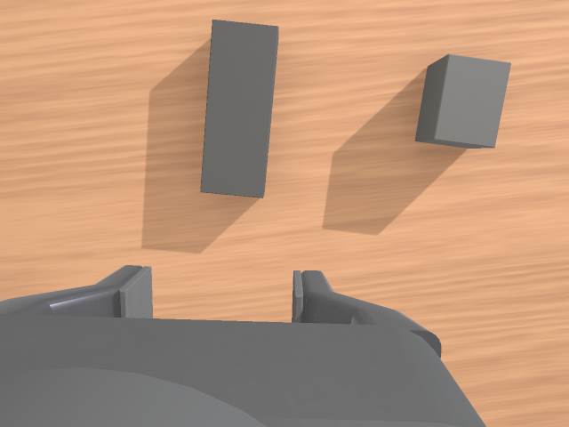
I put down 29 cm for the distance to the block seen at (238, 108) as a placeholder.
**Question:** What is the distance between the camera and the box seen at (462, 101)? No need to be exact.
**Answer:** I'd say 31 cm.

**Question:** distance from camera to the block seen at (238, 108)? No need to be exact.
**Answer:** I'd estimate 33 cm.

